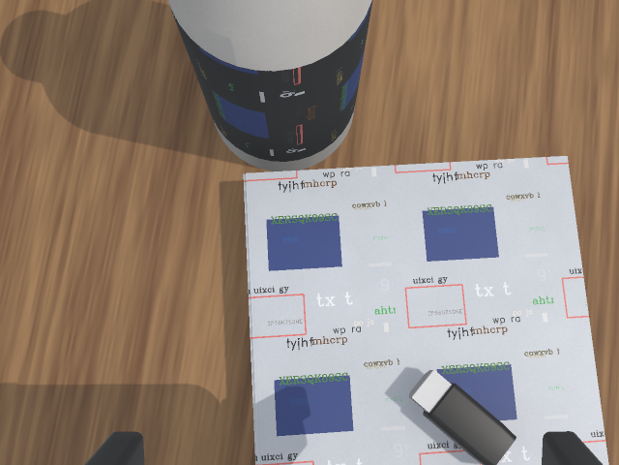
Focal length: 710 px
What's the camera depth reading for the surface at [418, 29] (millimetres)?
313 mm.
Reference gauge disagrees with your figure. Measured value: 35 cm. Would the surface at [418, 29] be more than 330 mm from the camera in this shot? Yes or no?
Yes.
